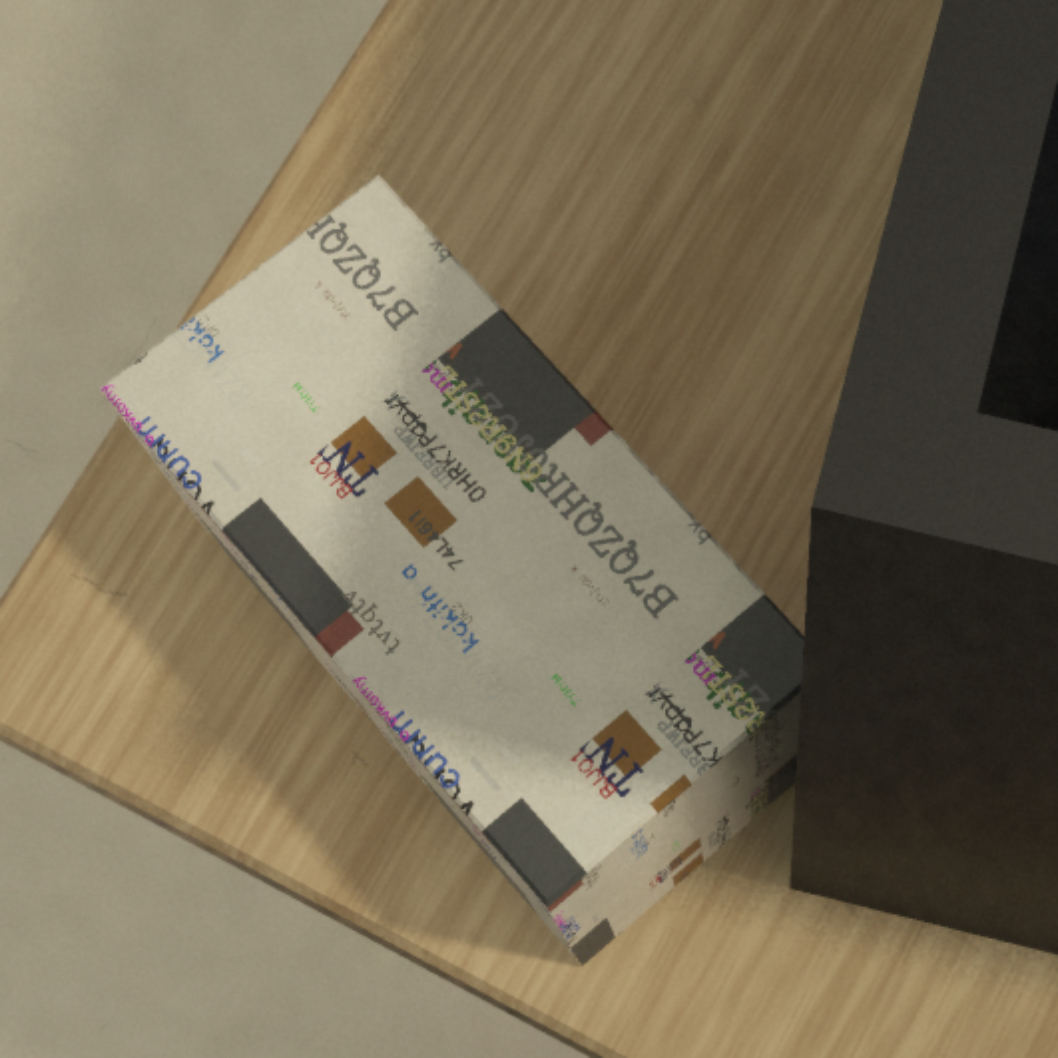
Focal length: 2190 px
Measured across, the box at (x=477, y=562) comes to 63mm.
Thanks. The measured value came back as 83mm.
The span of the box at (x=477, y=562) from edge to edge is 83mm.
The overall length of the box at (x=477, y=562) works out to 175mm.
